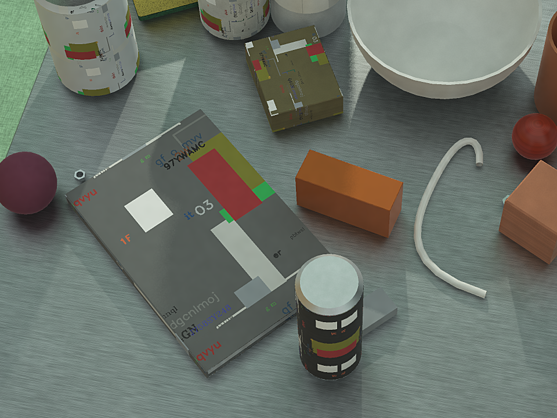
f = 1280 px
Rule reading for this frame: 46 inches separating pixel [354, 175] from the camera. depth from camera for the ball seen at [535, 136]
around 47 inches

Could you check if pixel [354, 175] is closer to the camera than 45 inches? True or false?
false

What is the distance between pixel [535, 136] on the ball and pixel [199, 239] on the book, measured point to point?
around 12.9 inches

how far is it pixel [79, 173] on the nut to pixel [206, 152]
around 4.9 inches

